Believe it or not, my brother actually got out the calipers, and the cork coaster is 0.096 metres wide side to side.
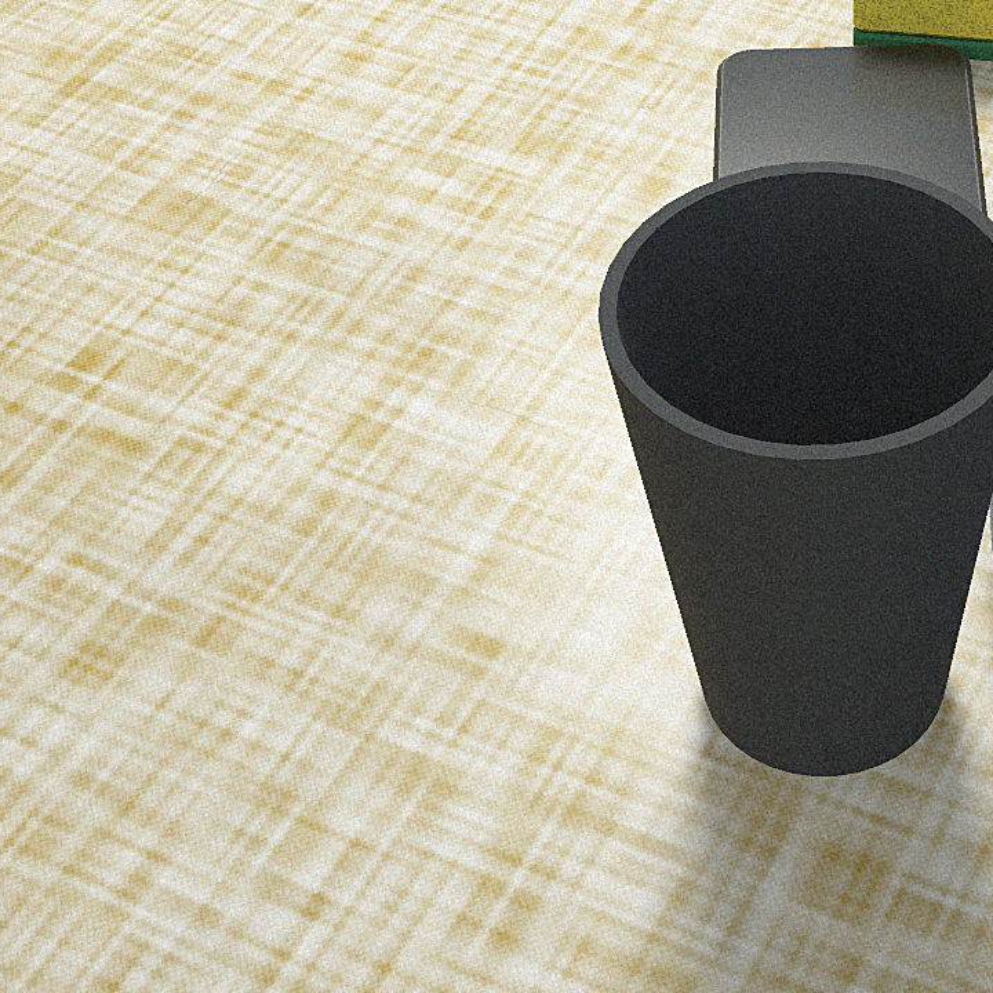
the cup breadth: 0.065 metres
